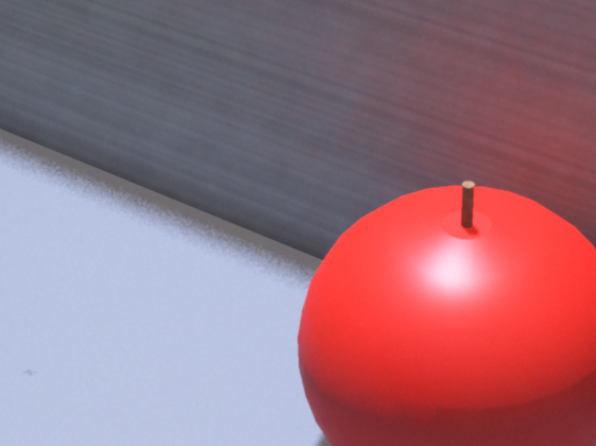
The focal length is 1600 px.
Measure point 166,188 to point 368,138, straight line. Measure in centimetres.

8.1

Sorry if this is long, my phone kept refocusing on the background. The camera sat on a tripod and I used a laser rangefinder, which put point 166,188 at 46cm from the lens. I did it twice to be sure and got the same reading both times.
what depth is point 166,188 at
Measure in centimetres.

46

